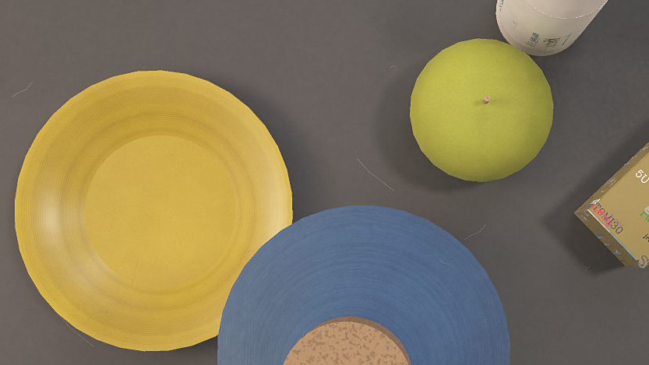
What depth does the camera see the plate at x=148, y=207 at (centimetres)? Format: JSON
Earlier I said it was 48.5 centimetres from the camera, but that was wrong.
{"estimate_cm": 54.2}

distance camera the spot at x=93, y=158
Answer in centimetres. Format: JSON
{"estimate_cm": 54.4}

